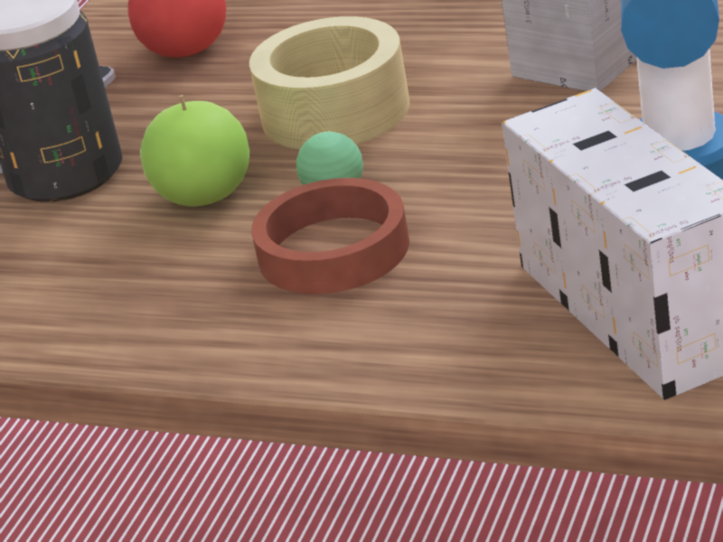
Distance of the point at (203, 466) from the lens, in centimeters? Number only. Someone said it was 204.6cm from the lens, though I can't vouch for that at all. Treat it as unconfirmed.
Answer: 224.4
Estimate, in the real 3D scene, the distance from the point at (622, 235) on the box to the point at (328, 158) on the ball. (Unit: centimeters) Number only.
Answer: 28
